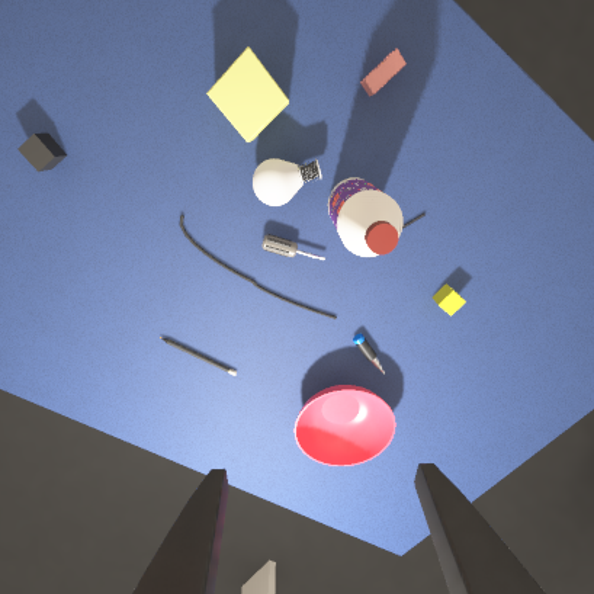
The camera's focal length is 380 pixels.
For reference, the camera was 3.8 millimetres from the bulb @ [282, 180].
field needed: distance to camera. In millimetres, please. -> It looks closer to 470 millimetres, so I'd double-check that 3.8 millimetres.
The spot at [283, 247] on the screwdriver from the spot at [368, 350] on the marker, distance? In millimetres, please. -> 220 millimetres
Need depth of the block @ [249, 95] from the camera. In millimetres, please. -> 426 millimetres
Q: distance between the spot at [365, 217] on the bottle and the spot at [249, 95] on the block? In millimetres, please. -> 186 millimetres
